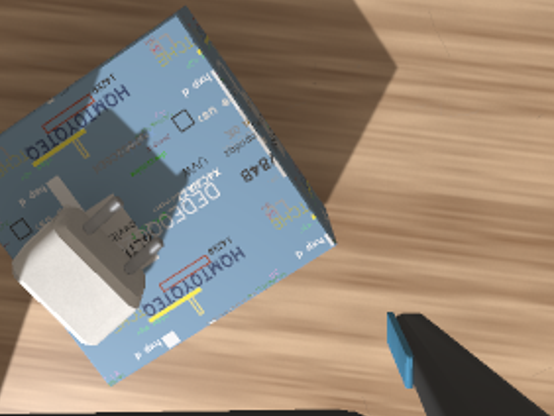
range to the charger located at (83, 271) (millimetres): 250
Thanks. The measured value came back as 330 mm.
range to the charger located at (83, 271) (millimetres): 330
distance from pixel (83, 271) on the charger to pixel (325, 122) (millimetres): 148
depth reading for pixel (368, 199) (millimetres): 421
